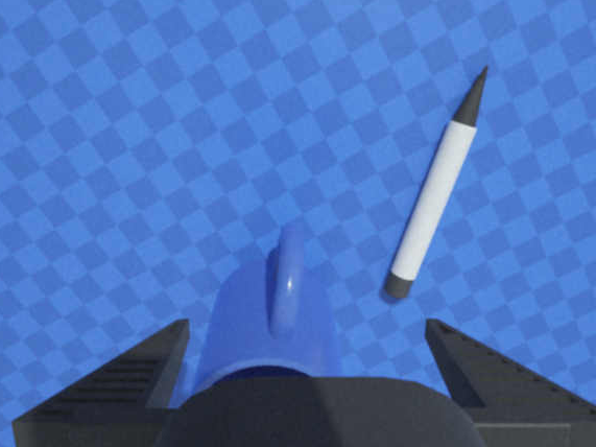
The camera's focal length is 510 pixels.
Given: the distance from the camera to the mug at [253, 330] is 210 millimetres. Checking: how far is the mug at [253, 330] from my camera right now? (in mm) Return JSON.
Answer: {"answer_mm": 210}
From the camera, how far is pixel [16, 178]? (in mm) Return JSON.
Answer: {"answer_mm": 263}
